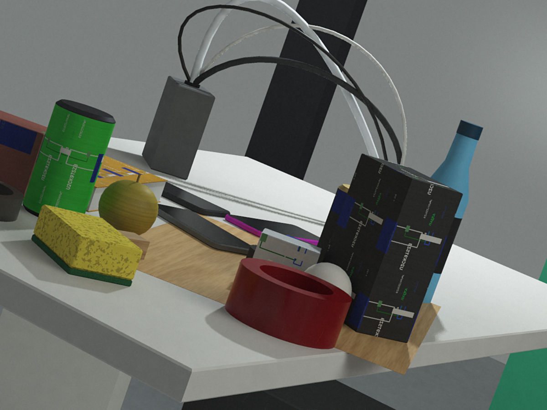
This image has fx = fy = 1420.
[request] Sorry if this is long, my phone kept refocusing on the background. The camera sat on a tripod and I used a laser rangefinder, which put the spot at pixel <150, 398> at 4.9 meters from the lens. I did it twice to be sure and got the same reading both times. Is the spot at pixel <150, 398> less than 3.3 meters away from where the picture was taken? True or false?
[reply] False
